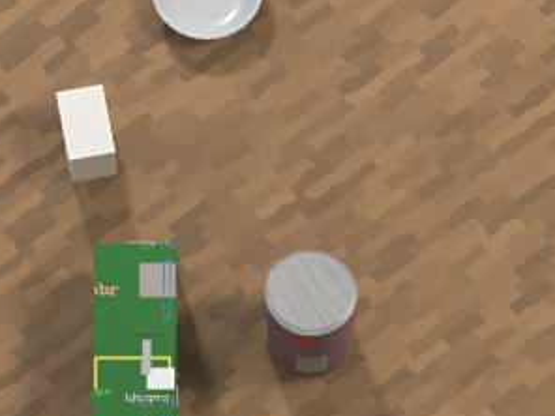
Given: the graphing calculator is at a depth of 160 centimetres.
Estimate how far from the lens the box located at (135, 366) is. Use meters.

about 2.74 m

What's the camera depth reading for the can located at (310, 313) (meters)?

about 2.71 m

